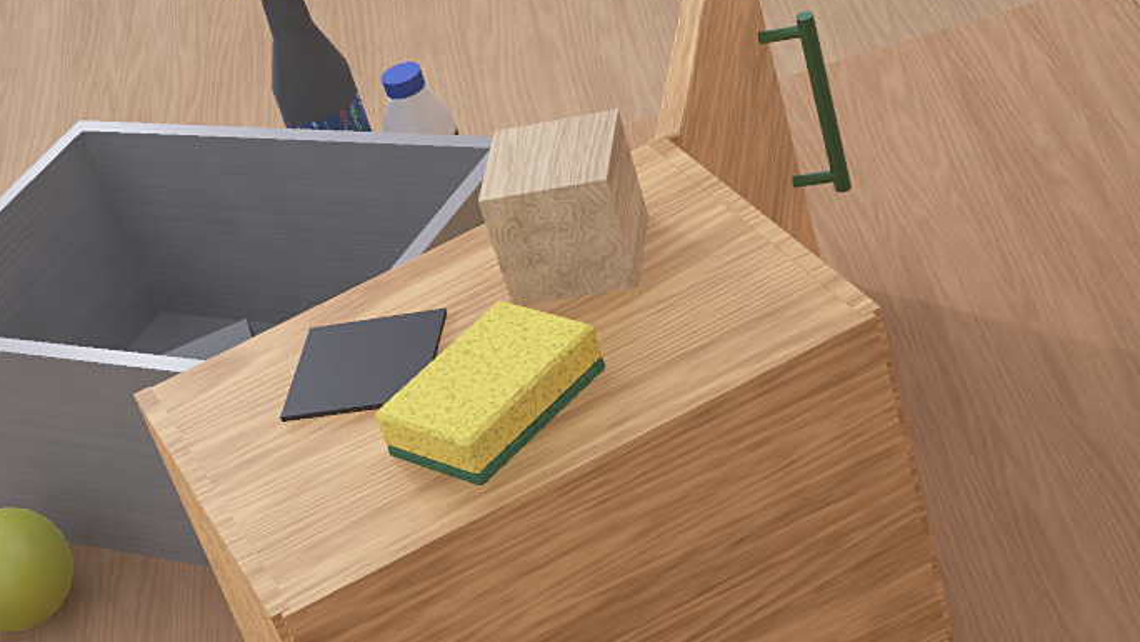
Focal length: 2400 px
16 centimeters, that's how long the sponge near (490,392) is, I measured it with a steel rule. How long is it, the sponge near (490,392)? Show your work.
Actual size ≈ 16.0 cm, as given
So the length is 16.0 cm.
